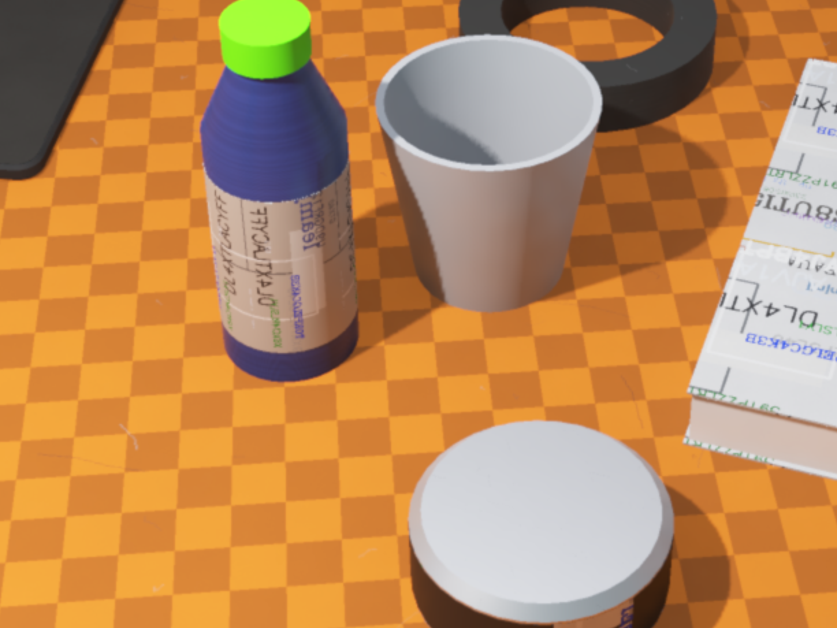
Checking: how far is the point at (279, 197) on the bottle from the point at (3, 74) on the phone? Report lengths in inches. I get 9.5 inches.
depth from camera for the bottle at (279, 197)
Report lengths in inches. Close to 27.4 inches.
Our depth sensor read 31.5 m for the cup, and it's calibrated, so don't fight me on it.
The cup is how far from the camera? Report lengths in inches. 31.5 m can't be right. It looks like about 31.5 inches.
